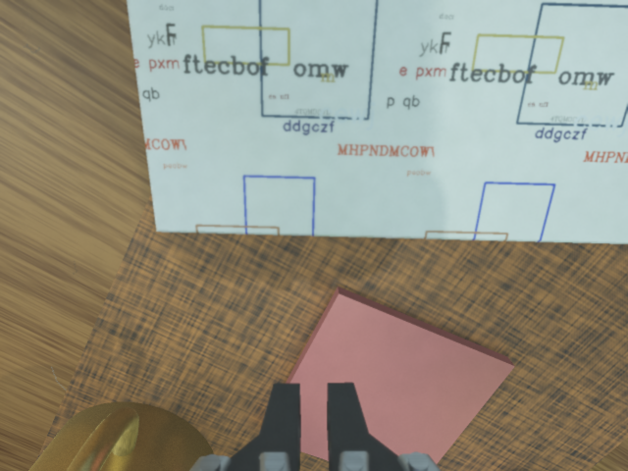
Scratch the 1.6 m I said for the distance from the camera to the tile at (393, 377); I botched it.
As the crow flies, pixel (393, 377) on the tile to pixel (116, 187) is 0.155 m.
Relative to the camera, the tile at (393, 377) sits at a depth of 0.177 m.
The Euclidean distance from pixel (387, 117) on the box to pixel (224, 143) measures 0.043 m.
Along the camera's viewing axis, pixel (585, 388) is 0.188 m out.
